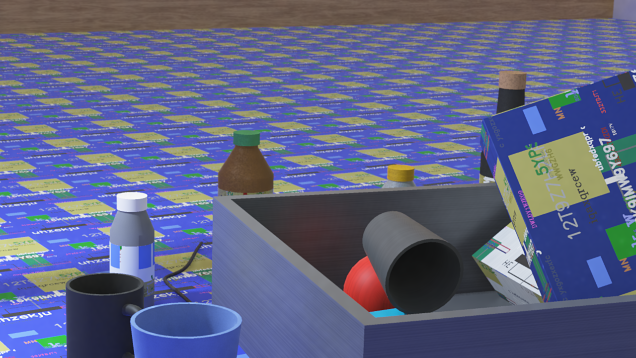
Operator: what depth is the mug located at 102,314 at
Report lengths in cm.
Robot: 102.6 centimeters.
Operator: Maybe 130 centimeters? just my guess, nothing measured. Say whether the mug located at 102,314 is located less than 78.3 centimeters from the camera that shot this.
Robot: No.
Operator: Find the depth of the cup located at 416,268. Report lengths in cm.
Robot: 108 centimeters.
